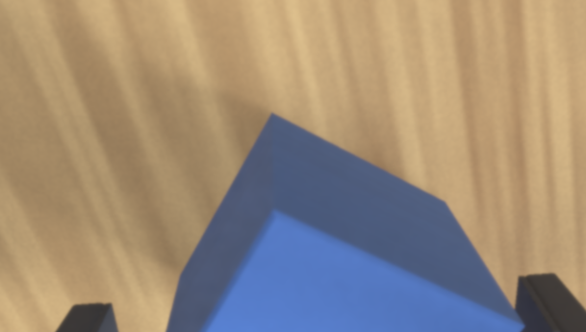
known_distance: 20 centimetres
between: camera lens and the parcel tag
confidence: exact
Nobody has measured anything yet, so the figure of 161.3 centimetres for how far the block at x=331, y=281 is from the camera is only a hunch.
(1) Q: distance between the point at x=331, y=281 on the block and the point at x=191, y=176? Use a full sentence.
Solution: Measured point to point, the point at x=331, y=281 on the block and the point at x=191, y=176 are 4.5 centimetres apart.
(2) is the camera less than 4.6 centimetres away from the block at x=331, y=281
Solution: No
